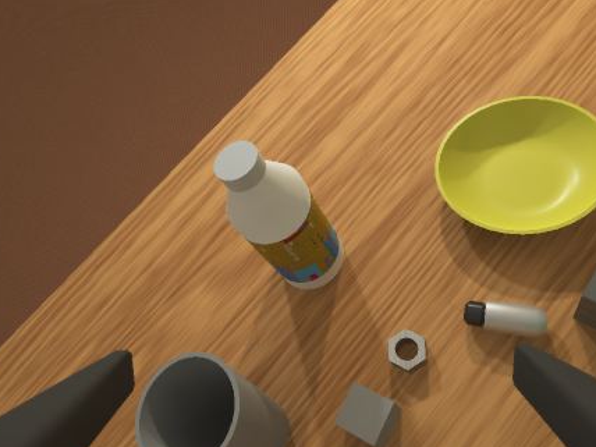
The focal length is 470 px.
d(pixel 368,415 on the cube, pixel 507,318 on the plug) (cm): 11
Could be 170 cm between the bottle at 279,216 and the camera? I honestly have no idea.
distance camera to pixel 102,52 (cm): 226
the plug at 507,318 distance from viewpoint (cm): 31
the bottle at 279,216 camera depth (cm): 31
